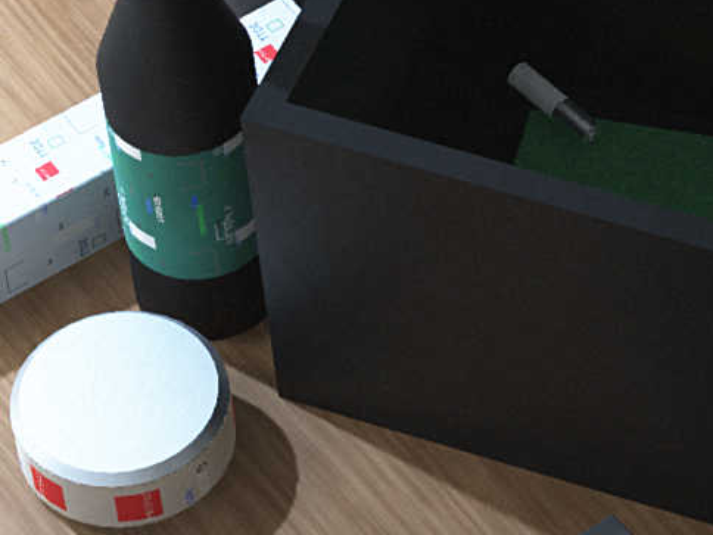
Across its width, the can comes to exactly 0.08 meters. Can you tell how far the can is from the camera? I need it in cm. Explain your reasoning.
Actual size ≈ 8.0 cm (from the question)
Opposite edges: (17, 440), (230, 398)
Apparent size = √((230 - 17)² + (440 - 398)²) = 217 px
Focal length ≈ 4860 px
Distance from the camera = focal length · actual size / apparent size = 4860 · 8.0 / 217 = 179.2 cm
